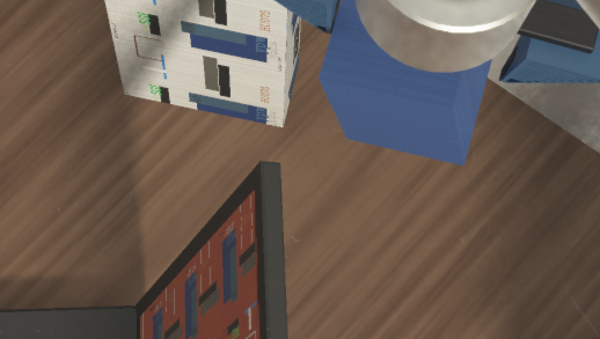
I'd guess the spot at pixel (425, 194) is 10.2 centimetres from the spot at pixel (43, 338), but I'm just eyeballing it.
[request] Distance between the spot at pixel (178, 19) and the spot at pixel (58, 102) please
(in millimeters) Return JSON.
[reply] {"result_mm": 125}
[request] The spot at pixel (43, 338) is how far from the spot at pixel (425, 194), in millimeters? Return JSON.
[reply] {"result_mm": 207}
